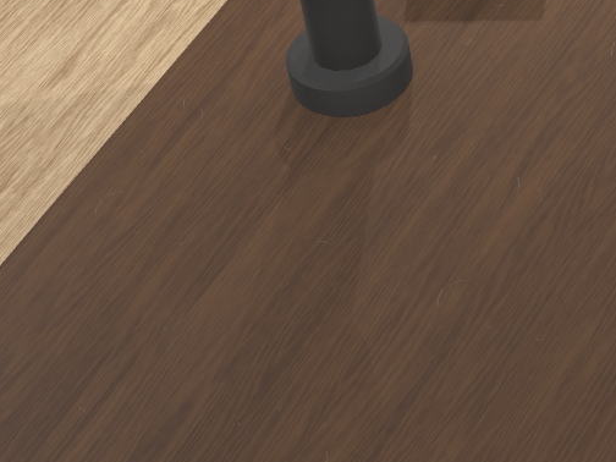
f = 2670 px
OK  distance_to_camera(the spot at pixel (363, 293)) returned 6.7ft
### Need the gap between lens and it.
The depth is 6.7ft.

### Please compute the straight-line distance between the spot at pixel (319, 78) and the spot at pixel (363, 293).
Straight line: 0.8ft.

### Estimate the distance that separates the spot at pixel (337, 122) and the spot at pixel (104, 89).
Straight line: 3.9ft.

